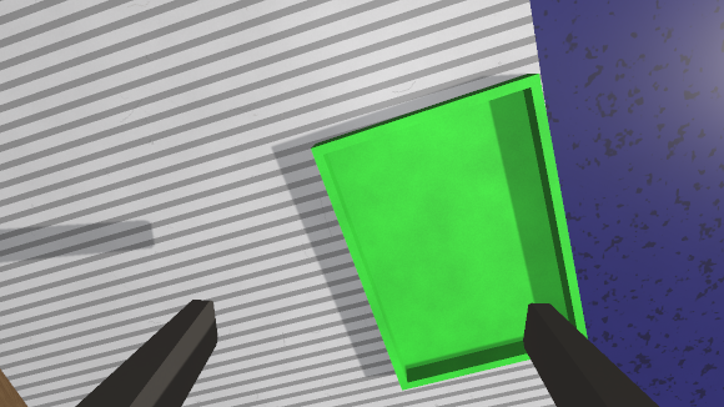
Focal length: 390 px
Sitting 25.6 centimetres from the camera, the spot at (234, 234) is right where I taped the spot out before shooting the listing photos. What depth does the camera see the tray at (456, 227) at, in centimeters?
24.5 centimetres.
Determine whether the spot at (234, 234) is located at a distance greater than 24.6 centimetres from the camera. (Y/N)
Y.
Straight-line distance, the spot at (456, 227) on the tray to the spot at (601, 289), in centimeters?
11.1 centimetres.
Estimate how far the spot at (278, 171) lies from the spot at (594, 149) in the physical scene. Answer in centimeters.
19.1 centimetres.
